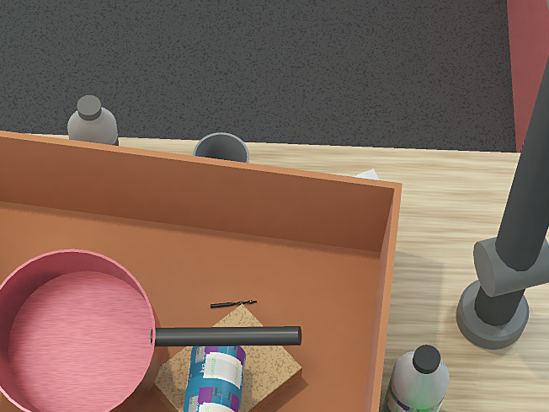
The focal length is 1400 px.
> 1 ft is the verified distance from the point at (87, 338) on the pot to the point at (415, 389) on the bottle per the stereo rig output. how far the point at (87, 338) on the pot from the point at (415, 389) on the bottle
From the point at (87, 338) on the pot to the point at (415, 389) on the bottle it is 1 ft.
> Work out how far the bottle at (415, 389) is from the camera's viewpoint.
The camera sees the bottle at (415, 389) at a depth of 3.9 ft.
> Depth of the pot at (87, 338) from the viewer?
Relative to the camera, the pot at (87, 338) sits at a depth of 4.2 ft.
